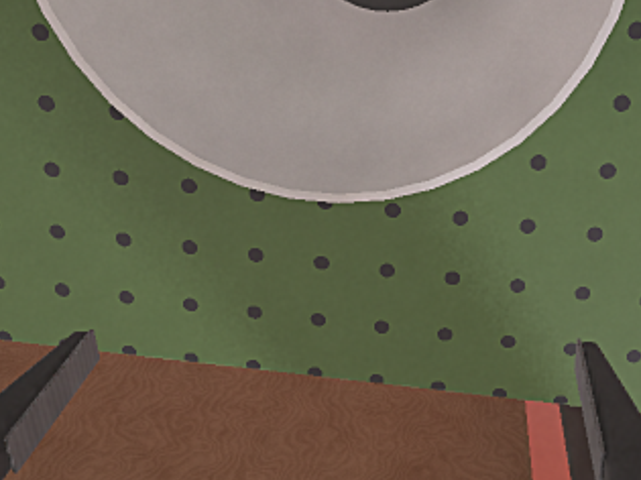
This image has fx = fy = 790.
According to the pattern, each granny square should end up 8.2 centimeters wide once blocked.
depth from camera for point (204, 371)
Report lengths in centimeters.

89.3 centimeters

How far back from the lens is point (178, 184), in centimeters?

32.1 centimeters

